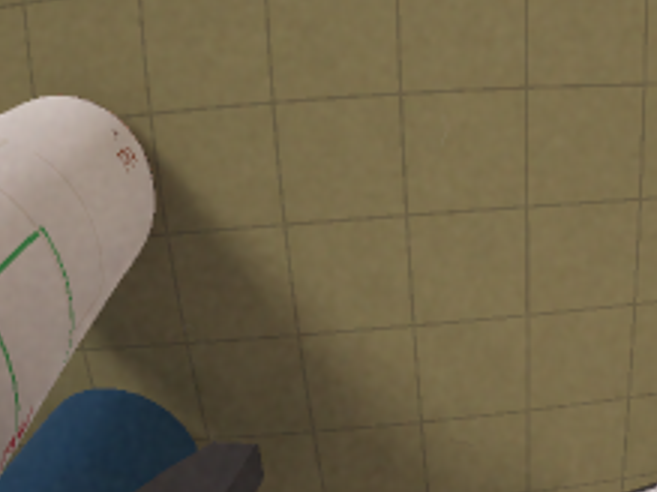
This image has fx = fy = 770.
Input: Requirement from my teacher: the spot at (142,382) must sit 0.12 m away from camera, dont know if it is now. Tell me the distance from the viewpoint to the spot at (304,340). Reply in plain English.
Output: Around 0.224 m.
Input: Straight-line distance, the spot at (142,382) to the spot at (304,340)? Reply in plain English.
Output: Approximately 0.053 m.
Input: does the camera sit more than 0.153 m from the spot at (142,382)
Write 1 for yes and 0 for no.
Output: 1
